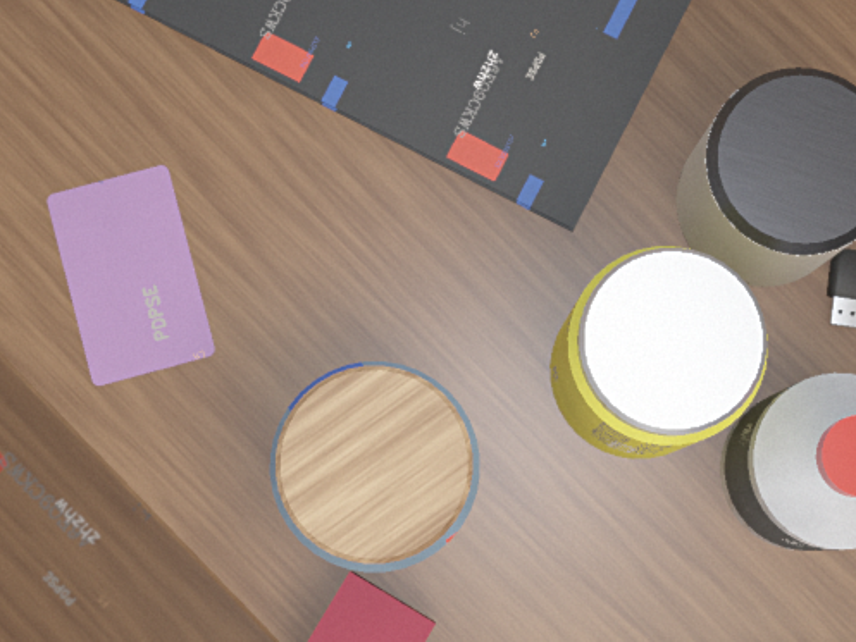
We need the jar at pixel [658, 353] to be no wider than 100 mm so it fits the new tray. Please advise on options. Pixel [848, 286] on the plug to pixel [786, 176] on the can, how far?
Around 113 mm, point to point.
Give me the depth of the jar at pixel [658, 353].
The jar at pixel [658, 353] sits about 824 mm away.
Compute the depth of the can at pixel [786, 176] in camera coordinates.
That's 867 mm.
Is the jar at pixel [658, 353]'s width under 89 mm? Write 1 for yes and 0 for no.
1
